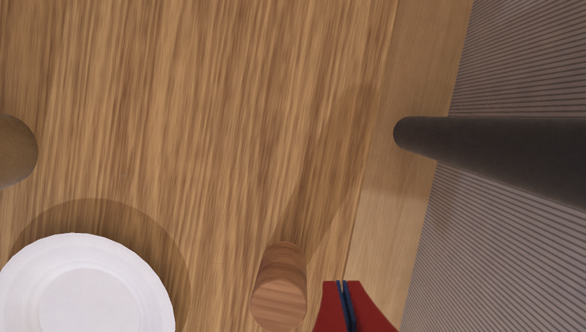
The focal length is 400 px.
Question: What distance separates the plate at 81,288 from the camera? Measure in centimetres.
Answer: 31.1 centimetres

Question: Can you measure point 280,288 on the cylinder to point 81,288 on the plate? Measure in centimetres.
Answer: 17.4 centimetres

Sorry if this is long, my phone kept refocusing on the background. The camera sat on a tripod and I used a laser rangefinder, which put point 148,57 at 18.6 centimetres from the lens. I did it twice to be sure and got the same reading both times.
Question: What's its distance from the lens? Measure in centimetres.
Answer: 18.6 centimetres

